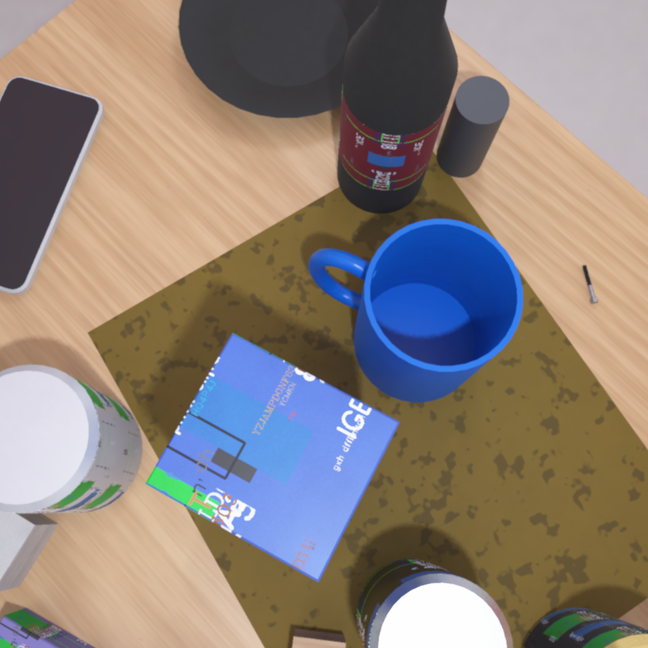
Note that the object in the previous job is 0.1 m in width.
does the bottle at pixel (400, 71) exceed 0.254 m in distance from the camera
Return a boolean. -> true
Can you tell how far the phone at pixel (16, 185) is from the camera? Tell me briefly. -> Roughly 0.526 m.
